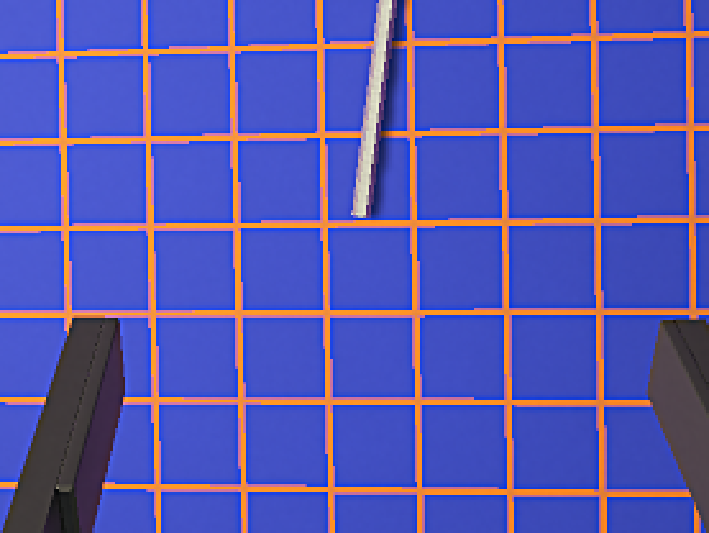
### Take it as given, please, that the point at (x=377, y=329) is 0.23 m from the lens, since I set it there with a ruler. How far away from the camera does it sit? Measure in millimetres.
230 millimeters

